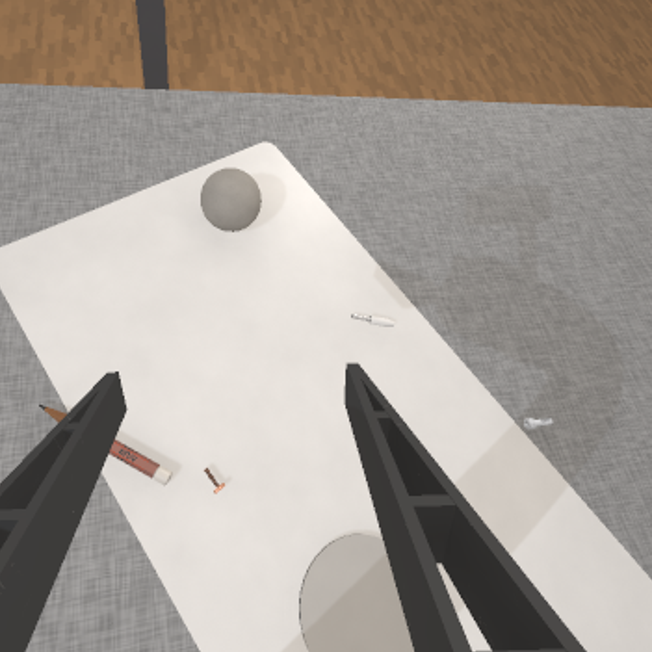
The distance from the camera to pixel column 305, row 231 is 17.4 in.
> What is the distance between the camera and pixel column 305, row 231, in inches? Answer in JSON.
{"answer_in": 17.4}
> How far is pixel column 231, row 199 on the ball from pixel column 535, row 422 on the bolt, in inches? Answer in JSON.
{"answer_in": 13.3}
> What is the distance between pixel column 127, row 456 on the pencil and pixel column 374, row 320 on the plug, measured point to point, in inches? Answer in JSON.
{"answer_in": 9.7}
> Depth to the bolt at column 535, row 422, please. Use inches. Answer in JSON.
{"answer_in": 16.3}
